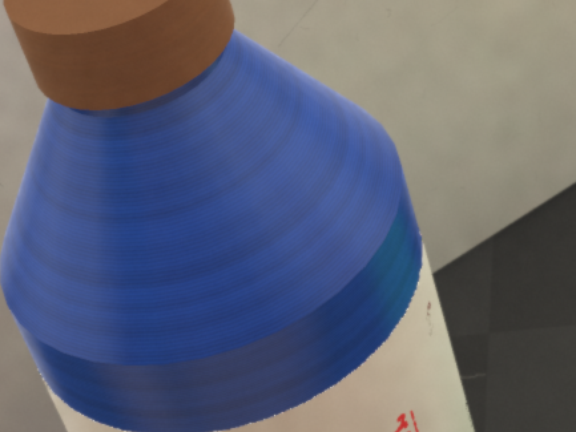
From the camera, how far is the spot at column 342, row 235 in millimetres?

261 mm or so.

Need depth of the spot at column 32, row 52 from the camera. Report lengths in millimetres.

Looks like 249 mm.

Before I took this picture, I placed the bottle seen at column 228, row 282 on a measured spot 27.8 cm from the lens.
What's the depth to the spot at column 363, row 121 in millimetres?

The camera is 304 mm from the spot at column 363, row 121.

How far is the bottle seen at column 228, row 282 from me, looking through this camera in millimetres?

278 mm, going by the figure you gave.

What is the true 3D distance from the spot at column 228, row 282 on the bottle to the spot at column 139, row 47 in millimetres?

Straight line: 39 mm.

